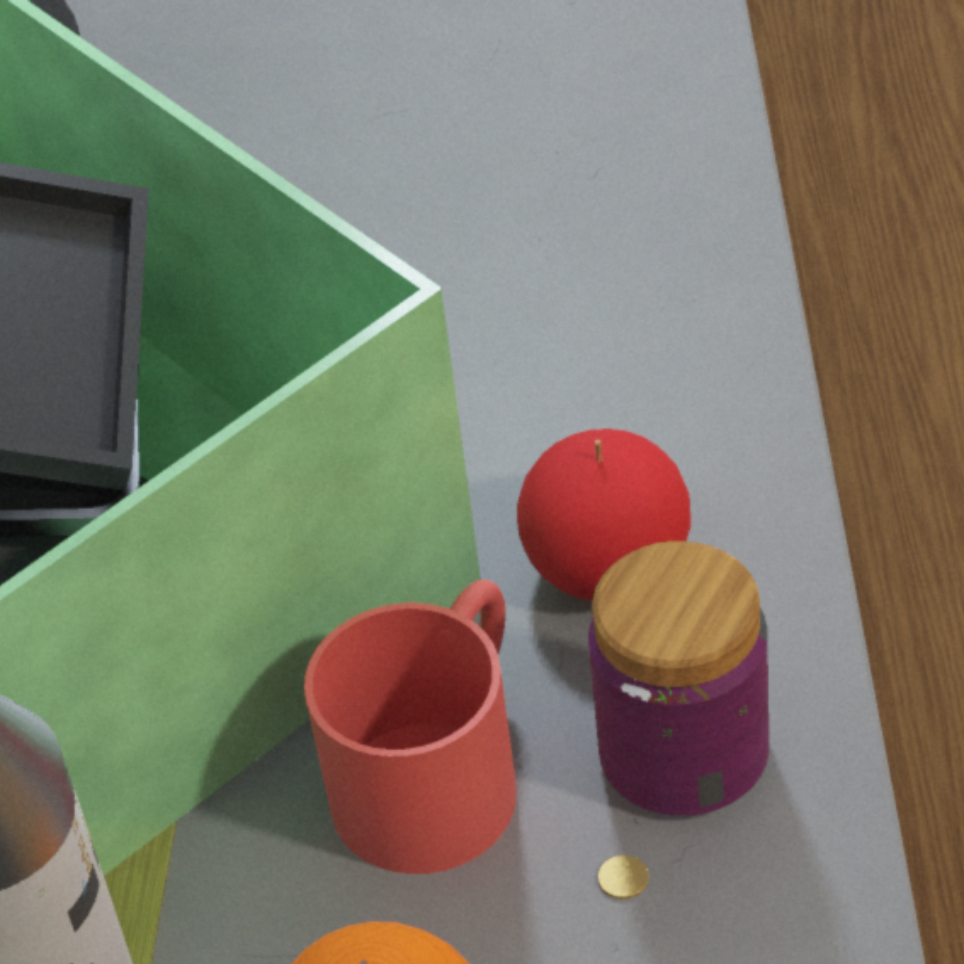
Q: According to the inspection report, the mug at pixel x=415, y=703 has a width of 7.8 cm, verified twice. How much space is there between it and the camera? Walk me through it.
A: Actual size = 7.8 cm (given)
Opposite edges: (314, 735), (508, 723)
Size in the image = √((508 − 314)² + (735 − 723)²) = 194 px
Focal length ≈ 2900 px
Depth = focal length × actual size / size in the image = 2900 × 7.8 / 194 = 116.6 cm
